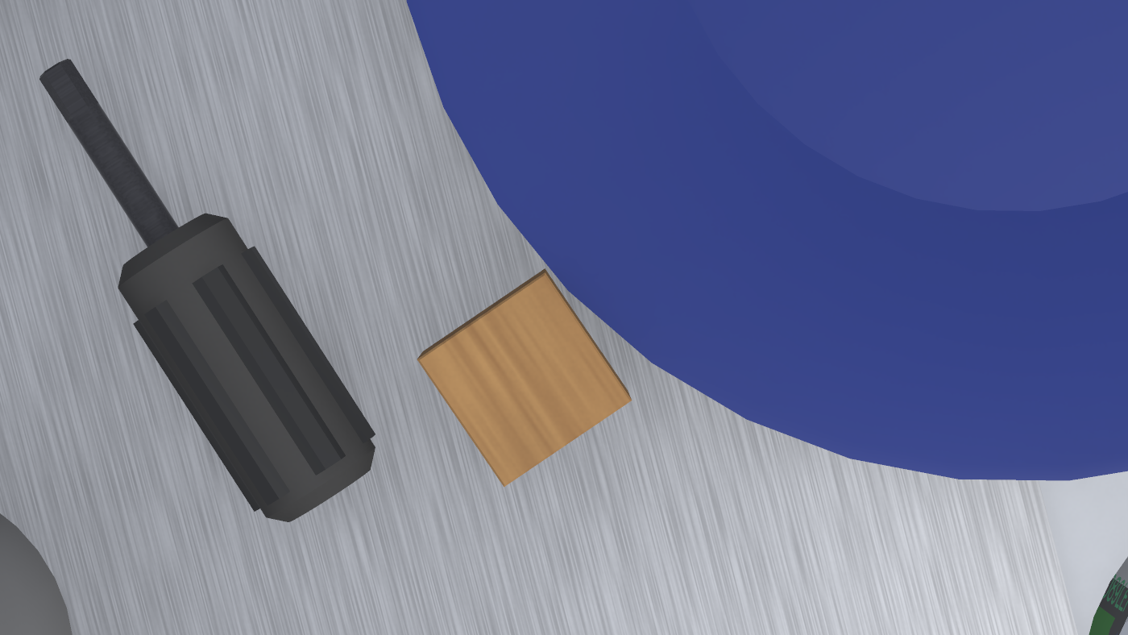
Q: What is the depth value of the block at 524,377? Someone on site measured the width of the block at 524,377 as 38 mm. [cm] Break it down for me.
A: True size ≈ 3.8 cm (from the question)
Endpoints: (459, 422), (589, 333)
Size in pixels = √((589 - 459)² + (422 - 333)²) = 158 px
Focal length ≈ 3040 px
Distance from the camera = focal length · true size / size in pixels = 3040 · 3.8 / 158 = 73.1 cm
